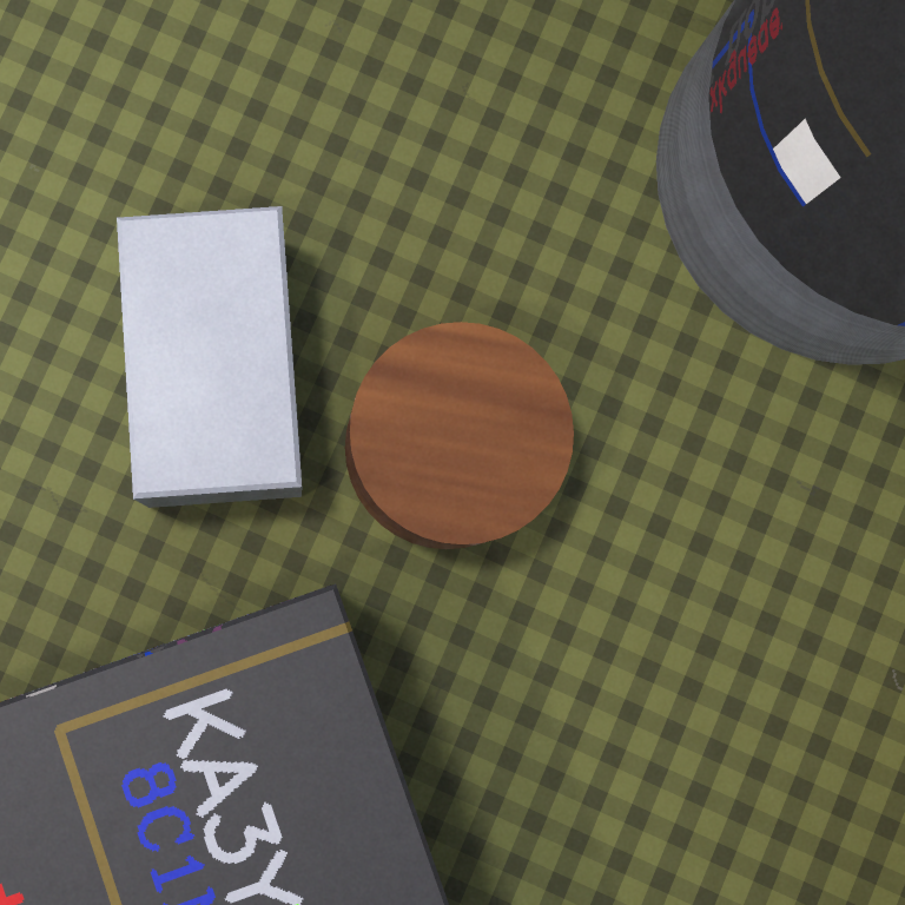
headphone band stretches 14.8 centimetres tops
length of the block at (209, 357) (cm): 5.8
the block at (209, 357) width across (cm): 3.3
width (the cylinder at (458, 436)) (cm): 4.6
